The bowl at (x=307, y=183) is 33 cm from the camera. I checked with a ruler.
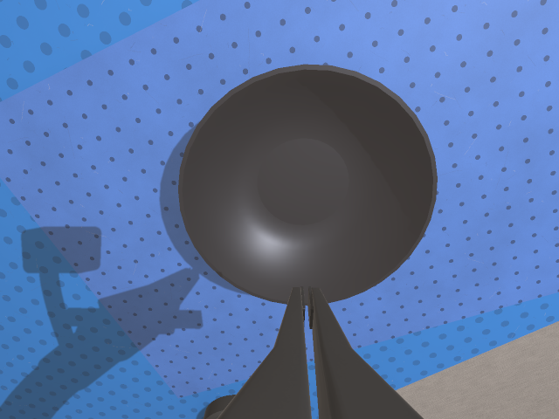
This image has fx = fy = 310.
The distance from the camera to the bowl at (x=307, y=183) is 33 cm.
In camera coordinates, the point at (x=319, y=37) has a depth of 28 cm.
